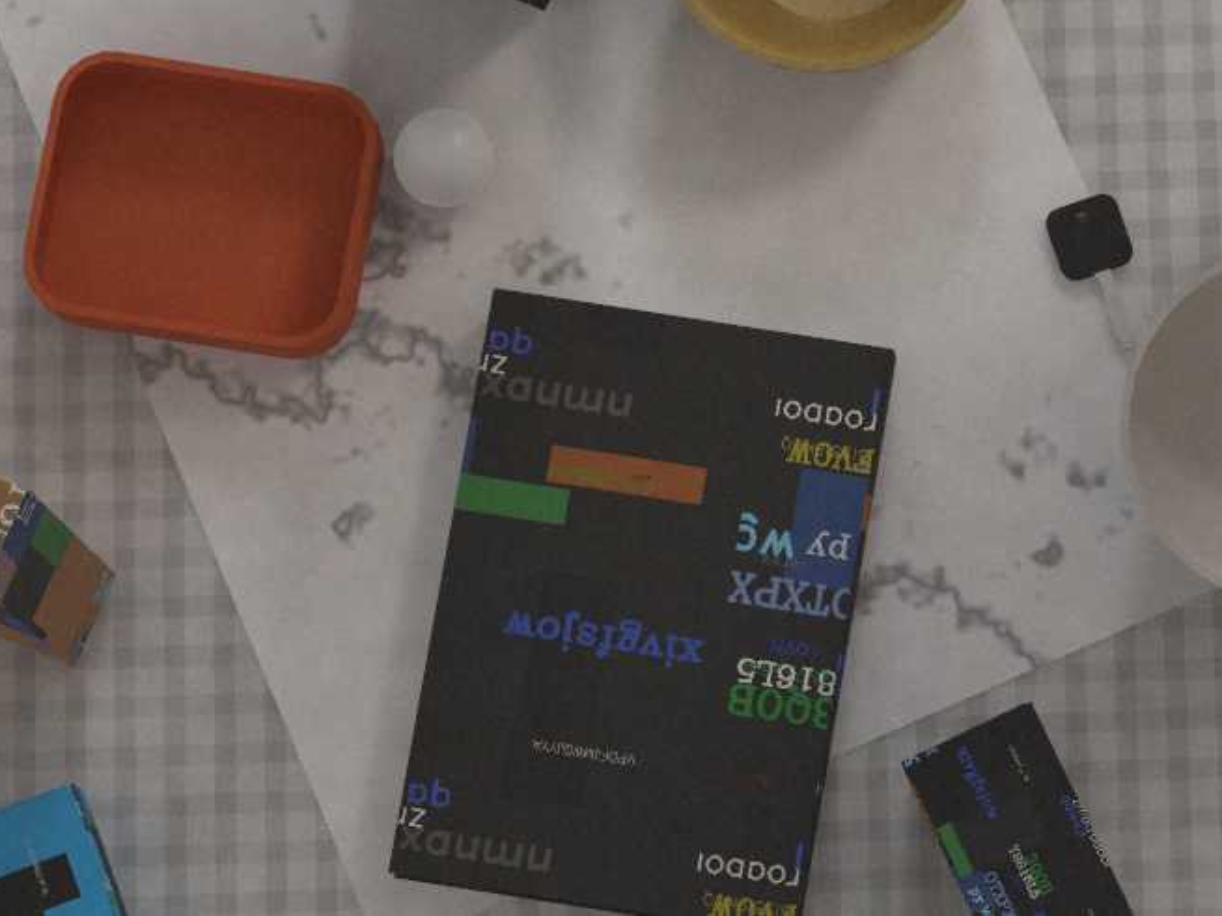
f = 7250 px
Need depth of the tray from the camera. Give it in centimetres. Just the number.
248
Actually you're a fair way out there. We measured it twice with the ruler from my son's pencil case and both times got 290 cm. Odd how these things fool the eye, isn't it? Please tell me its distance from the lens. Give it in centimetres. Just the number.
290
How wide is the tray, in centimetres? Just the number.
14
